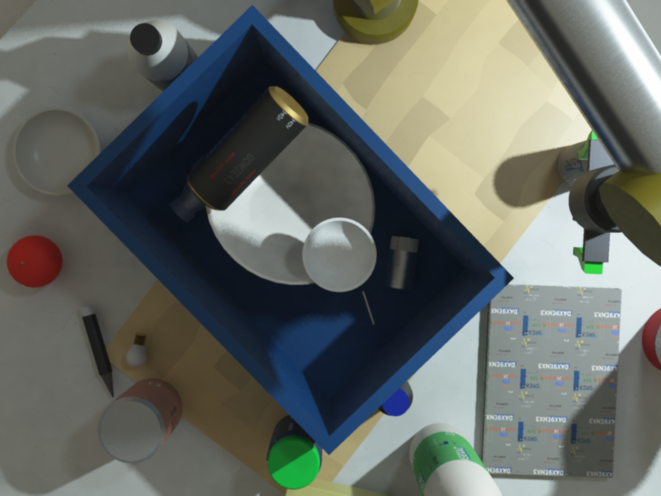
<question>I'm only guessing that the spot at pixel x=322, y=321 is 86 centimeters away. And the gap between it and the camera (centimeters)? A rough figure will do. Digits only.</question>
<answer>95</answer>
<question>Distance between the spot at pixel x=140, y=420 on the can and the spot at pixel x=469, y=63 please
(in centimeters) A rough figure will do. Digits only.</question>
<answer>57</answer>
